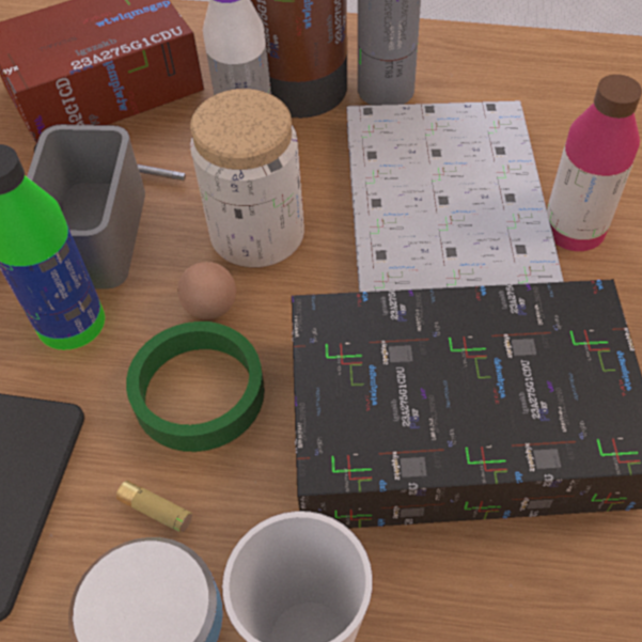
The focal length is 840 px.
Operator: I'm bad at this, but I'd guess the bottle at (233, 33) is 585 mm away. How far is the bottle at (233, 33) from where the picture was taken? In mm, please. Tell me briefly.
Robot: The bottle at (233, 33) sits 658 mm from the camera.
